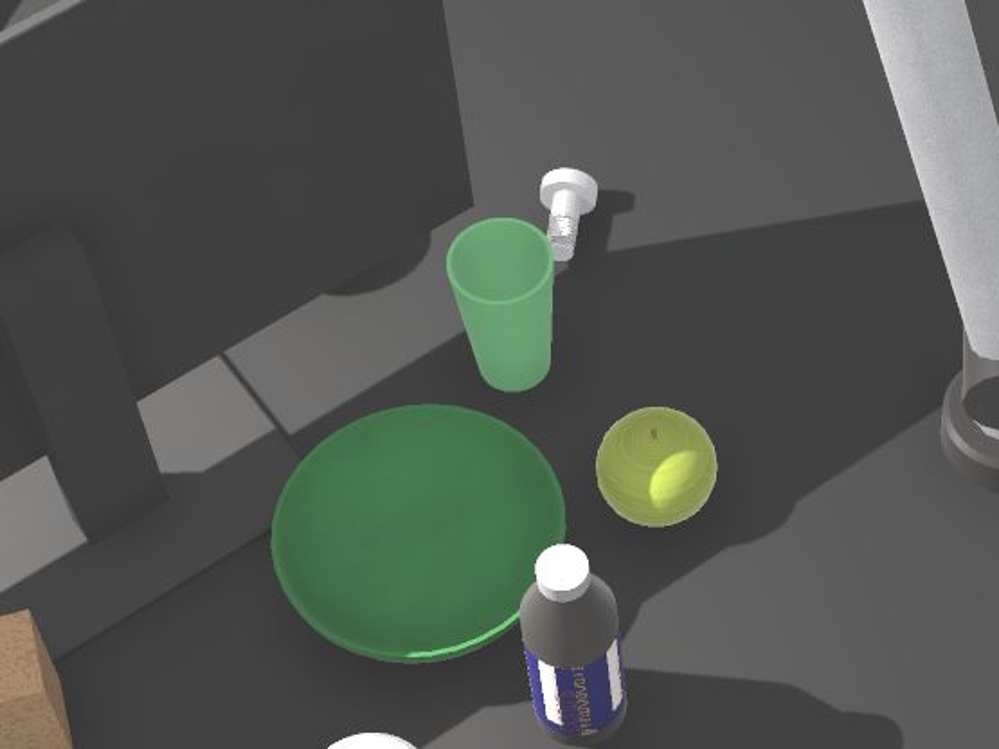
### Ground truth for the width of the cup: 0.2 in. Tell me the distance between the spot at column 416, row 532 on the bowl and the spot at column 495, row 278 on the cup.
0.6 ft.

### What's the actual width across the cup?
That 0.2 in doesn't fit this picture. I'd estimate 0.2 ft.

